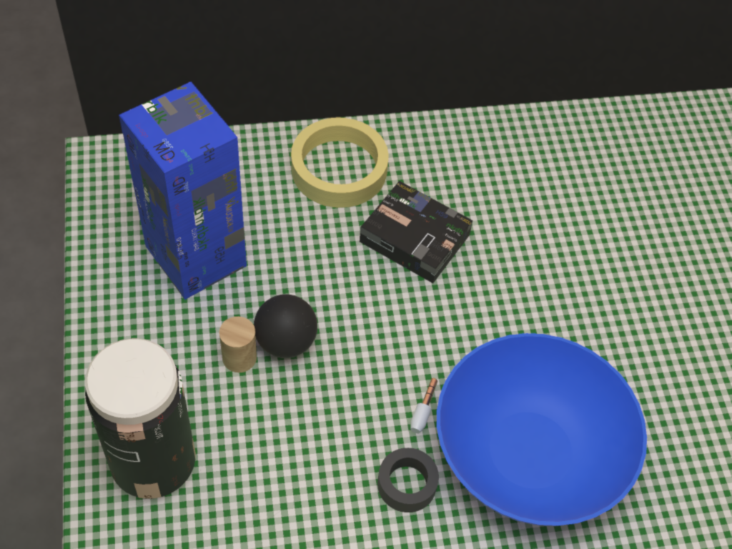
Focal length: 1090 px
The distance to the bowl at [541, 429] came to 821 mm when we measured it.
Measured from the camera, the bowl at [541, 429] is 821 mm away.
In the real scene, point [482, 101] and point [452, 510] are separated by 599 mm, point to point.
